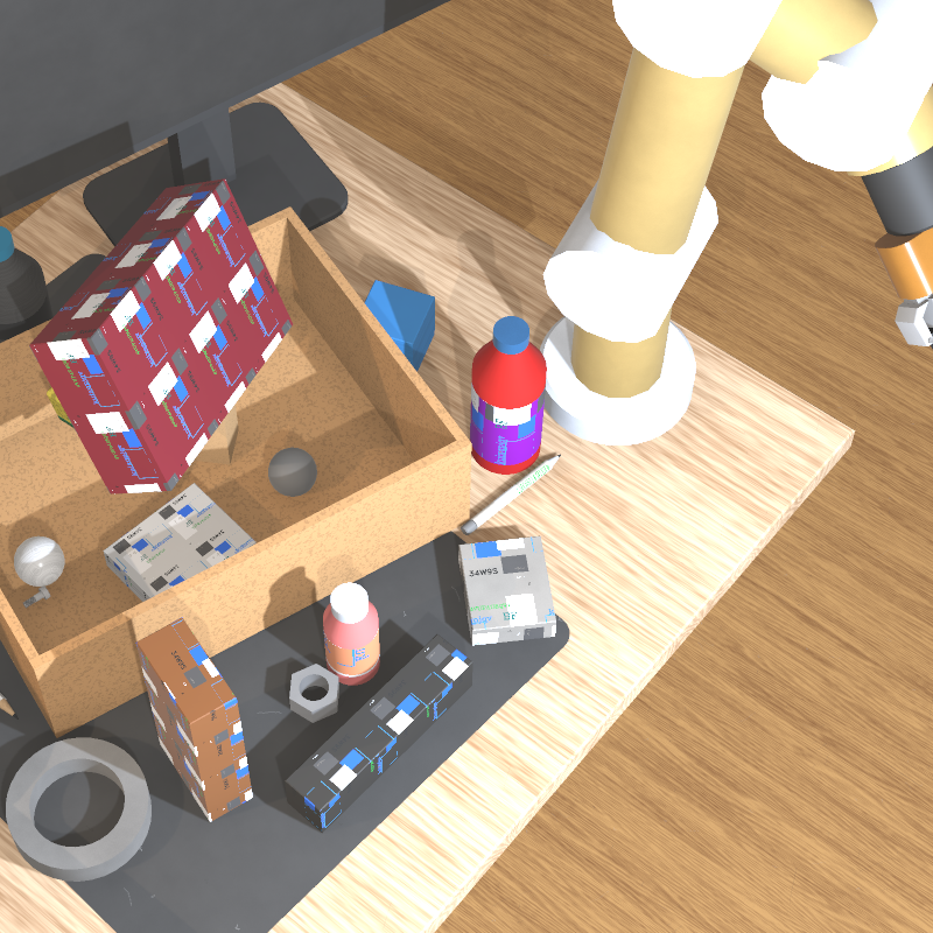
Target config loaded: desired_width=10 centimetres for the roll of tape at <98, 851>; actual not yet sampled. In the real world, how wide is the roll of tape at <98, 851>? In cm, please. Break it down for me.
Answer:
Depth ≈ 166.4 cm
Edges: (9, 830), (147, 789)
Span in pixels = √((147 − 9)² + (830 − 789)²) = 144 px
Focal length ≈ 2110 px
Physical span = depth × span in pixels ÷ focal length = 166.4 × 144 ÷ 2110 = 11.4 cm
